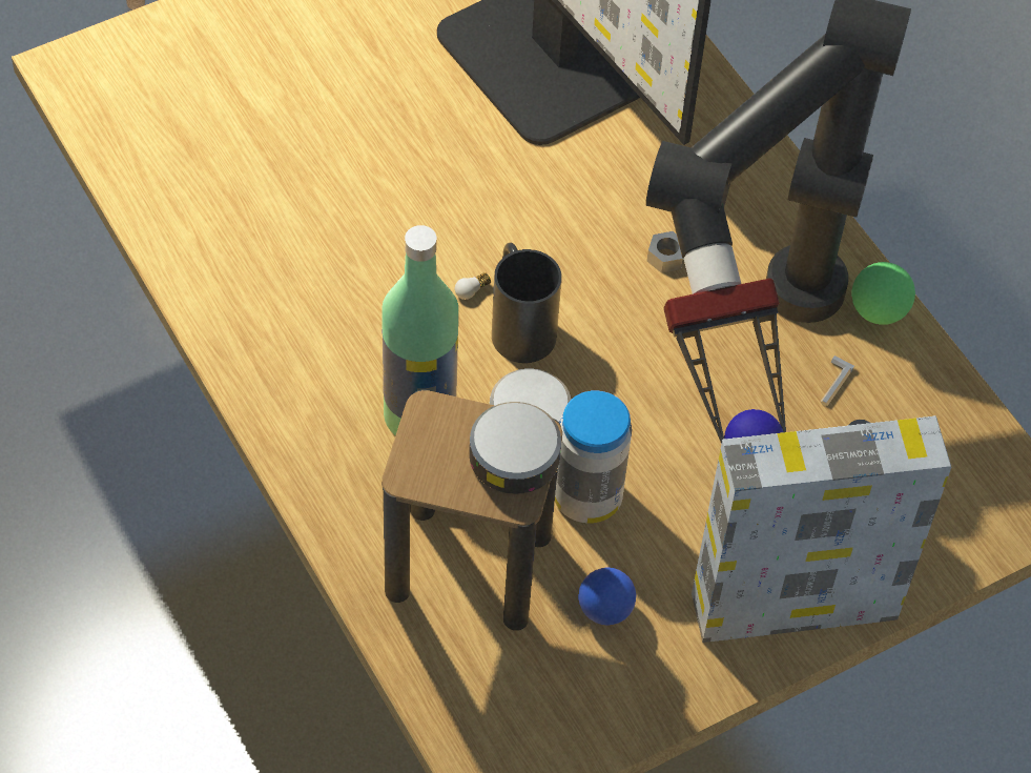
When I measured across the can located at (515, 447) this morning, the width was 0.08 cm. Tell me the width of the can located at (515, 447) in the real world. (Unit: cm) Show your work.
0.08 cm can't be right, so I'll go by the picture.
Depth ≈ 221.4 cm
Edges: (470, 448), (560, 448)
Size in the image = 560 - 470 = 90 px
Focal length ≈ 2400 px
True size = depth · size in the image / focal length = 221.4 · 90 / 2400 = 8.3 cm
